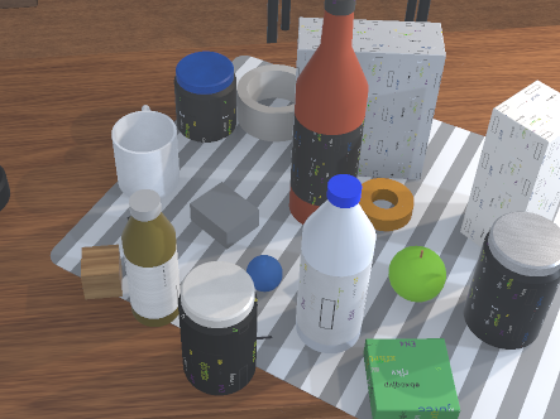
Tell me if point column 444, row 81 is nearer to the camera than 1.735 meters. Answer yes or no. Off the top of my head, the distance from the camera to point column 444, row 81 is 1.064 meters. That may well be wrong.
Yes.

